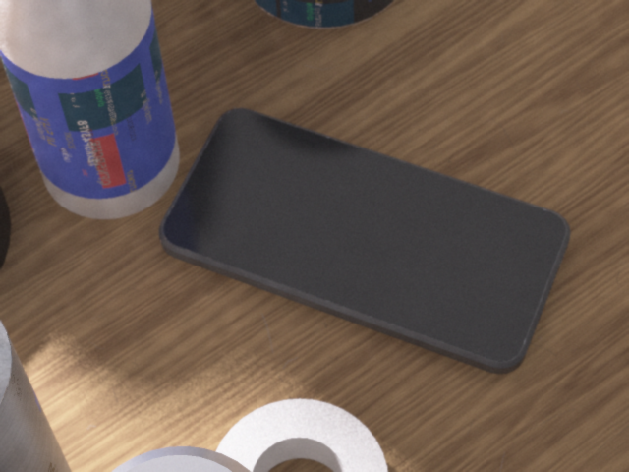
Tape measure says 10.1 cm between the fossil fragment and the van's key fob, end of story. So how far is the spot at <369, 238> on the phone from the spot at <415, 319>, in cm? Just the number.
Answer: 3.8
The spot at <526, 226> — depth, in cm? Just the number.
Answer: 54.1
